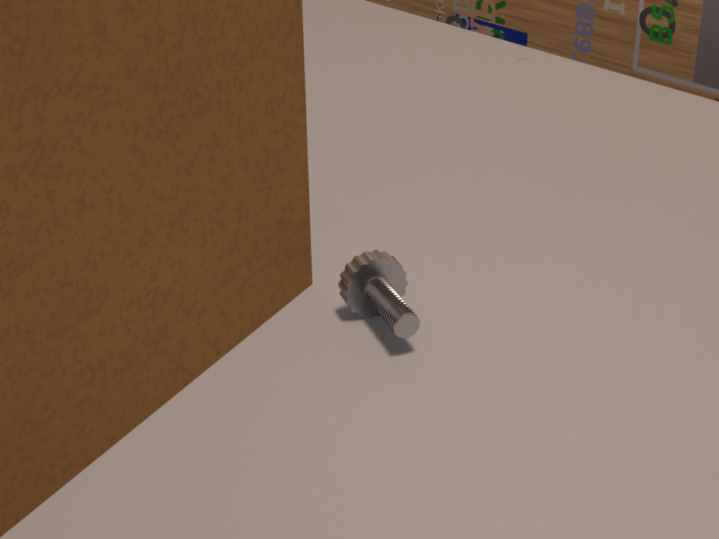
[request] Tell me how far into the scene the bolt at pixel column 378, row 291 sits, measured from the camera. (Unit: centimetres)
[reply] 43.5
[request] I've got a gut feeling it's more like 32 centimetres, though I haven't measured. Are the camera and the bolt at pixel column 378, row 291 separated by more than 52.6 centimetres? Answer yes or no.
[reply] No.
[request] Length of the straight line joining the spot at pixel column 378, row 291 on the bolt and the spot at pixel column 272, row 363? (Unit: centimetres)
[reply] 4.5
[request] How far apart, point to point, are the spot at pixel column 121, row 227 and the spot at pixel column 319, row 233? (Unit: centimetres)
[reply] 15
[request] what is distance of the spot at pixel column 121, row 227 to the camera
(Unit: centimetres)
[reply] 36.4
